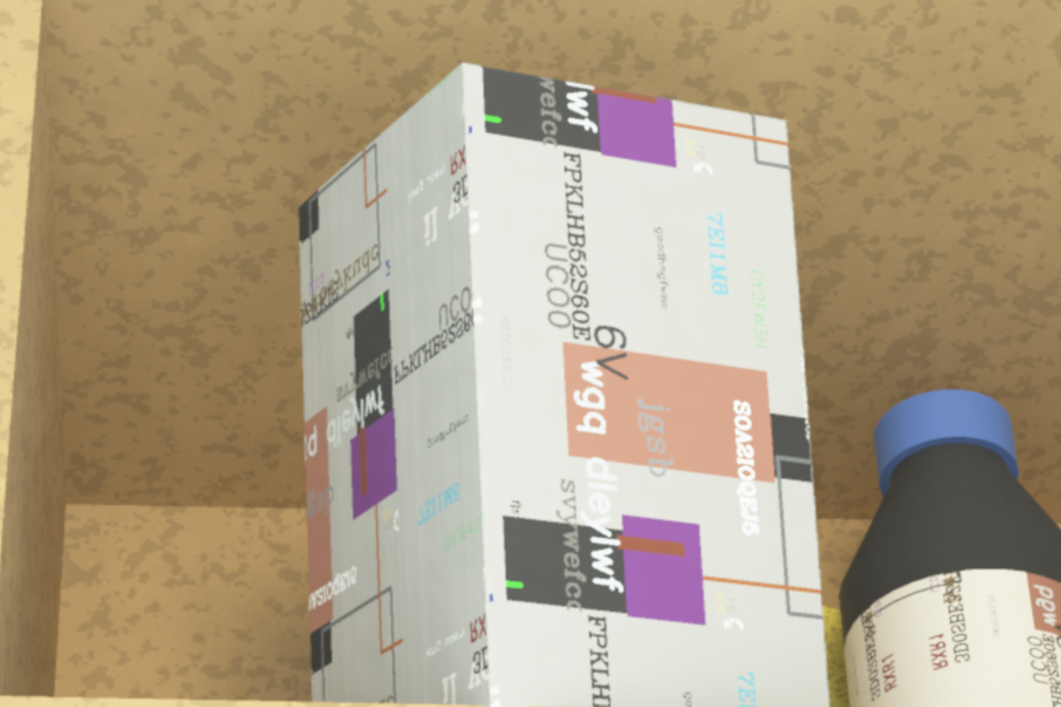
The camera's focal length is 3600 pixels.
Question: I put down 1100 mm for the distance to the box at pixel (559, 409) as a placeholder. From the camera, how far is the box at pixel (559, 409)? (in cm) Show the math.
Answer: Real span: about 9.5 cm
Edges: (305, 407), (805, 378)
Span in the image = sqrt((805 - 305)^2 + (407 - 378)^2) = 501 px
Distance = focal length * real span / span in the image = 3600 * 9.5 / 501 = 68.3 cm
